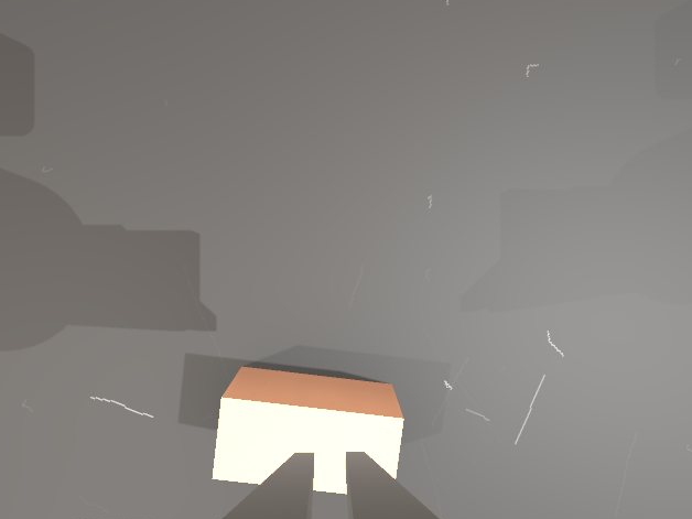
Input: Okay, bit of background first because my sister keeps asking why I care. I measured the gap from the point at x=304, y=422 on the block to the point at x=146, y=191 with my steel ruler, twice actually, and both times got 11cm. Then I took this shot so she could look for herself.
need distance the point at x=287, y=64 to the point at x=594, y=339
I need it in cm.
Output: about 16.8cm
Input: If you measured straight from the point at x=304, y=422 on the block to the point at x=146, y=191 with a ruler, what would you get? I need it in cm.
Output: 11cm
